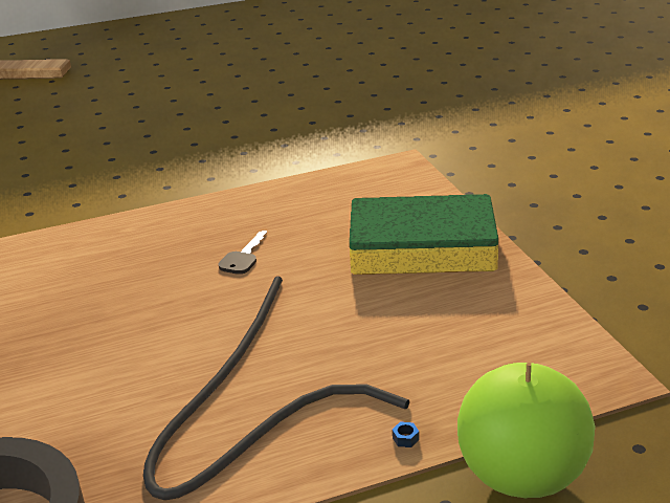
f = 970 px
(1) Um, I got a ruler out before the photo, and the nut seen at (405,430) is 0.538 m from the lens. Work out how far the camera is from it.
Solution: 0.538 m
